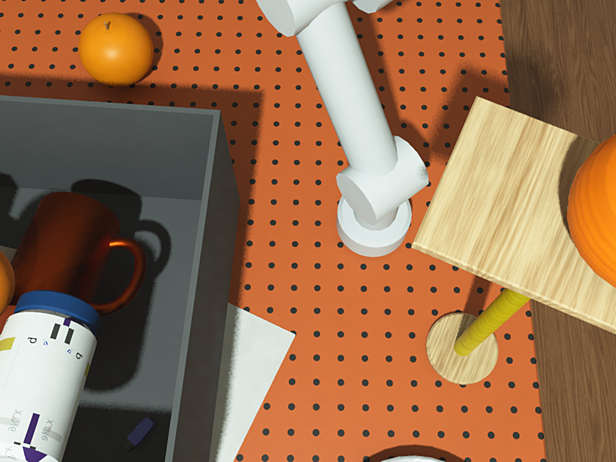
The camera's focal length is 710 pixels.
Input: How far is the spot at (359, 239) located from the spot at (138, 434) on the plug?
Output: about 25.5 cm
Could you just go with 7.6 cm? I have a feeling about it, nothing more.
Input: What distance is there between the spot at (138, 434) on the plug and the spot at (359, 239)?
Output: about 25.5 cm
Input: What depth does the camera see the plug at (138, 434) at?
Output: about 60.2 cm
